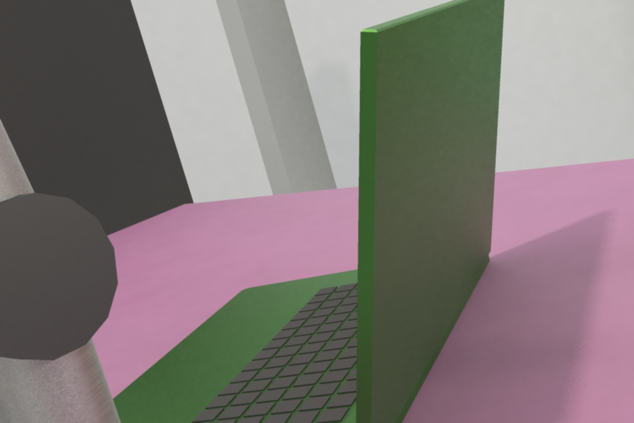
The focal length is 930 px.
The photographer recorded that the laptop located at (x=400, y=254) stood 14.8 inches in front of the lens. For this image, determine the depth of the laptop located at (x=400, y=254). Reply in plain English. The z-distance from the camera to the laptop located at (x=400, y=254) is 14.8 inches.
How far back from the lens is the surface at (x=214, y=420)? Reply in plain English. The surface at (x=214, y=420) has a depth from the camera of 17.6 inches.
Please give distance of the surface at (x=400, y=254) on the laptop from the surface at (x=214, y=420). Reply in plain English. In the real scene, the surface at (x=400, y=254) on the laptop and the surface at (x=214, y=420) are separated by 5.4 inches, point to point.
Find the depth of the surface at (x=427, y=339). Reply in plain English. The range from the camera to the surface at (x=427, y=339) is 17.5 inches.
